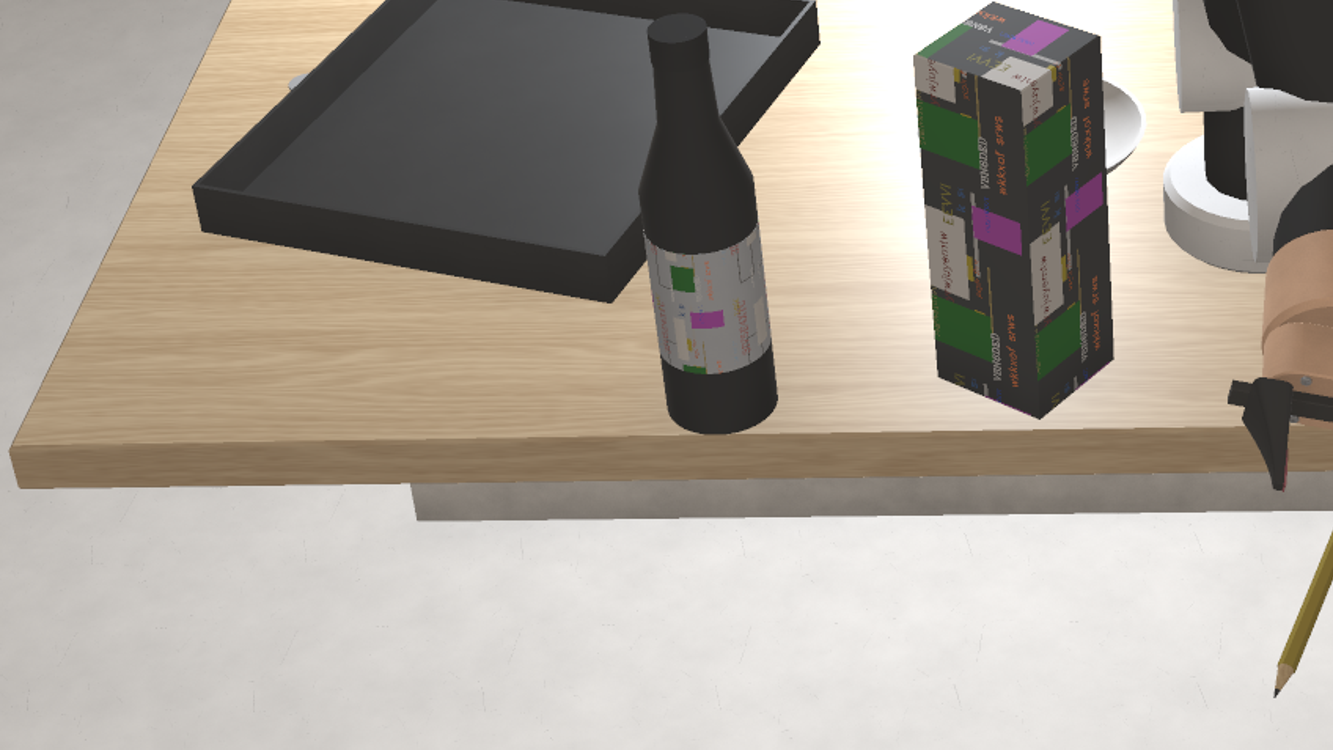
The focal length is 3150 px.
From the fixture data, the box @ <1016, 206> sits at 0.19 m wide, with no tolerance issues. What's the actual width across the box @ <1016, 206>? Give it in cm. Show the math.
Real size = 19.0 cm (as stated)
No estimate is needed, so the answer is 19.0 cm.
